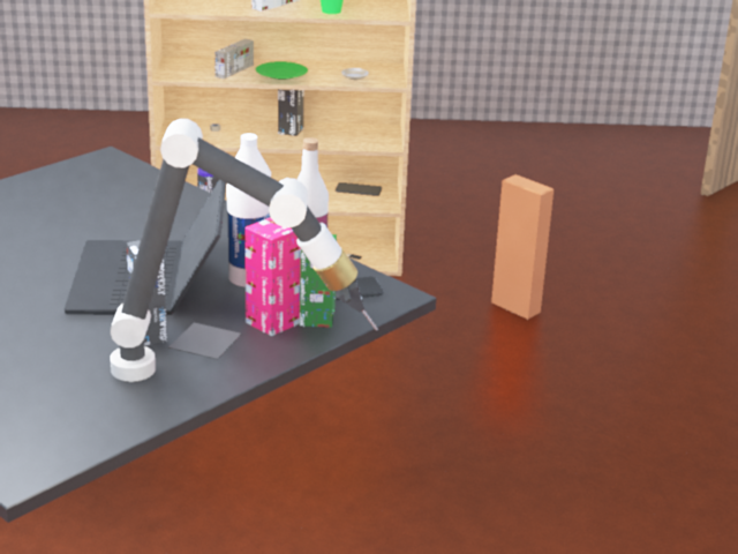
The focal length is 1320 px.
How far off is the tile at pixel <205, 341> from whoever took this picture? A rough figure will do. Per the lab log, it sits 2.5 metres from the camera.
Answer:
You said it's 2.5 metres.
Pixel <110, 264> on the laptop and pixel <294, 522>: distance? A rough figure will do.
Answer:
It comes to 0.9 metres.
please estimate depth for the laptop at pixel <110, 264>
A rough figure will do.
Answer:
The camera is 2.7 metres from the laptop at pixel <110, 264>.
